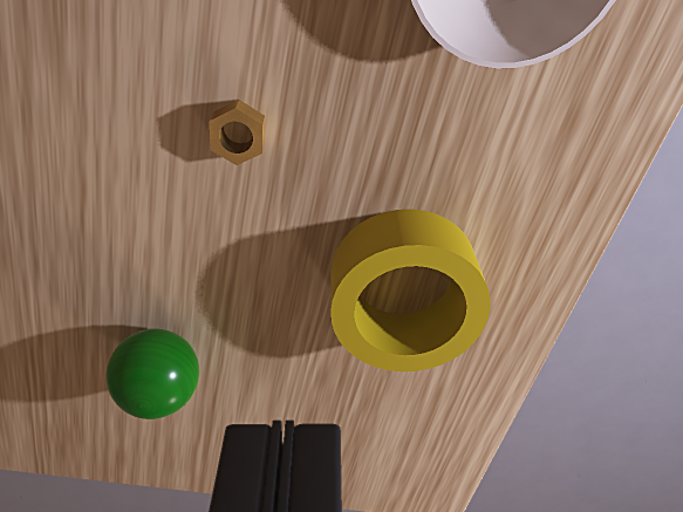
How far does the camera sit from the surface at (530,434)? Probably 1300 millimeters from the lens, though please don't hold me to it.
1529 millimeters
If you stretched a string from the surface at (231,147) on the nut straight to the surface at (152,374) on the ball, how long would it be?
168 millimeters
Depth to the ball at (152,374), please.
412 millimeters
